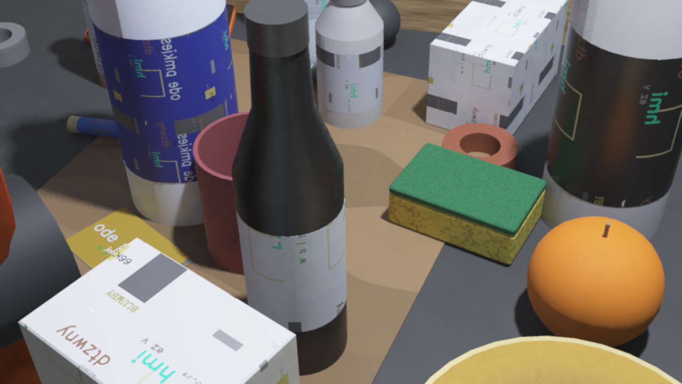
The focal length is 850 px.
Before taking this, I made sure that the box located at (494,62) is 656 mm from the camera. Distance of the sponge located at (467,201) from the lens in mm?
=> 594
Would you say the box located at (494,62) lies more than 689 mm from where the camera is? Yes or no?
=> no
